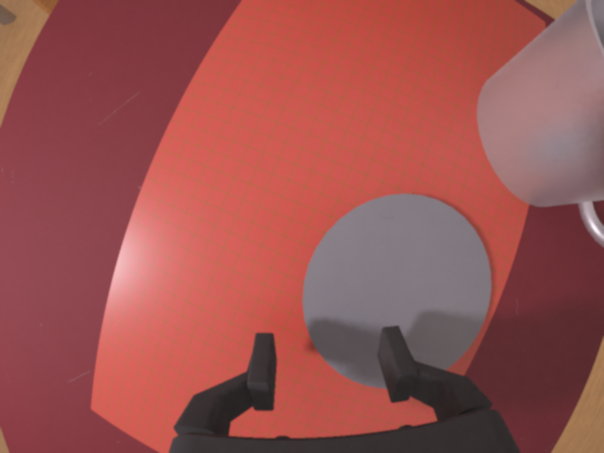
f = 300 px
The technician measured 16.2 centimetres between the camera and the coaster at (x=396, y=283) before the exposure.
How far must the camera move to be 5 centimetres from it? That would be 11.2 centimetres.
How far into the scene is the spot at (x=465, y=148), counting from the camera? That's 16.7 centimetres.
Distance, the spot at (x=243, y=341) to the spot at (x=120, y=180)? Straight line: 13.4 centimetres.
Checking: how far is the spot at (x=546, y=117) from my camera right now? Depth: 10.2 centimetres.
